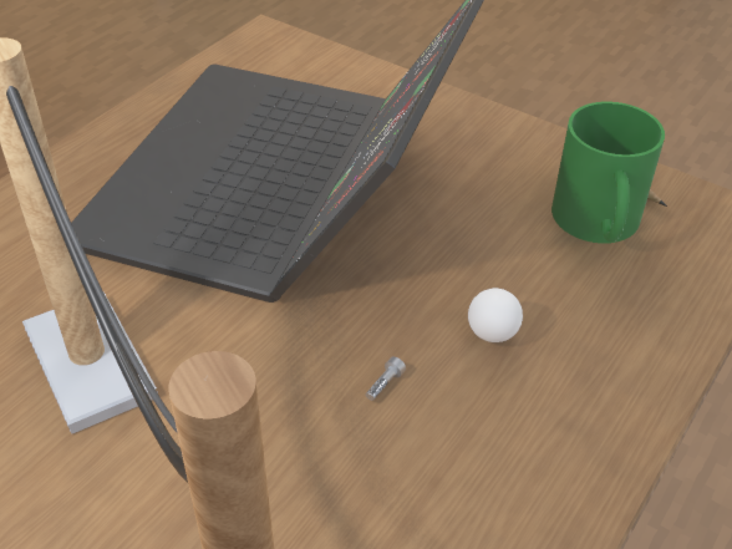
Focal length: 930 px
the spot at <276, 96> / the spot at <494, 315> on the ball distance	38.7 cm
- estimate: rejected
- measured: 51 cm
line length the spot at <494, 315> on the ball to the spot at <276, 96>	51 cm
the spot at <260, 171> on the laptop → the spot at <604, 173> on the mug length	41.7 cm
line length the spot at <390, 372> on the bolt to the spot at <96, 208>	42.7 cm
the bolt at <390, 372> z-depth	93.2 cm
